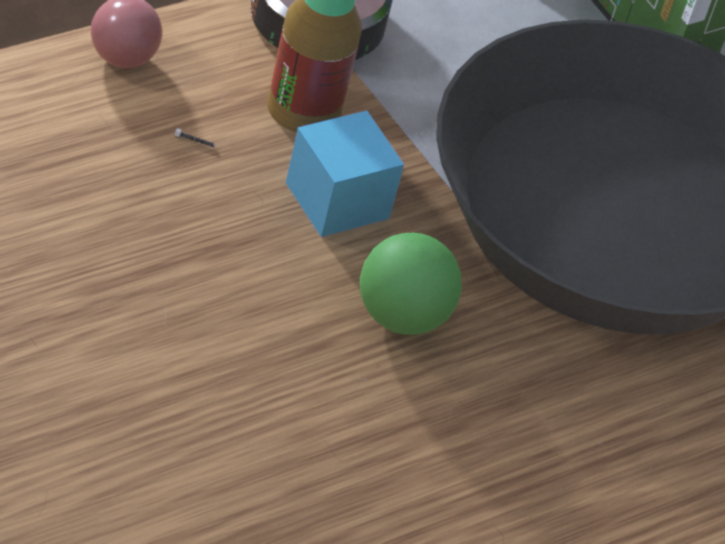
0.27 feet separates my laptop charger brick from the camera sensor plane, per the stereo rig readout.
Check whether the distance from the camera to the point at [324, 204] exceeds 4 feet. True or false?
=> true
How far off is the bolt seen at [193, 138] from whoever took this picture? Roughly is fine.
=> roughly 5 feet
